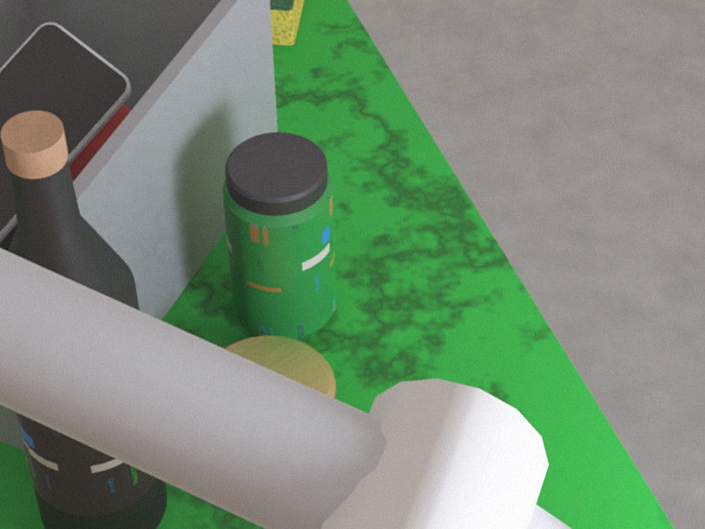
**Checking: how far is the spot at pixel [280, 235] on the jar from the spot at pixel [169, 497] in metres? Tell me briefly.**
My estimate is 0.171 meters.

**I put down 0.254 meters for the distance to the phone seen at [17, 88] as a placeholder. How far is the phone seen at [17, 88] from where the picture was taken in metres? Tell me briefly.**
1.114 meters, roughly.

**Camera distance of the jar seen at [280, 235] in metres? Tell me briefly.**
Roughly 1.104 meters.

